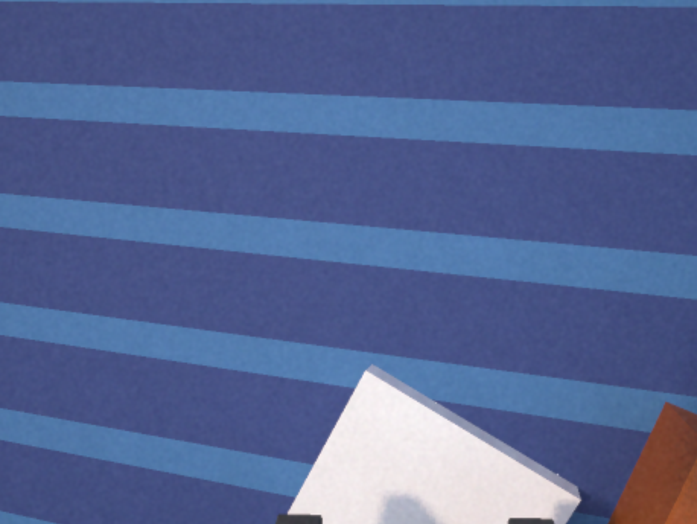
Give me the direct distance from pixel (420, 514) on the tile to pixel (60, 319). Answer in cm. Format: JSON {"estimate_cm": 11.9}
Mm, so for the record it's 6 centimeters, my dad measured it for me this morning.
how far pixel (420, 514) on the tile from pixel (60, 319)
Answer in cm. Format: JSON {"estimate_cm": 6}
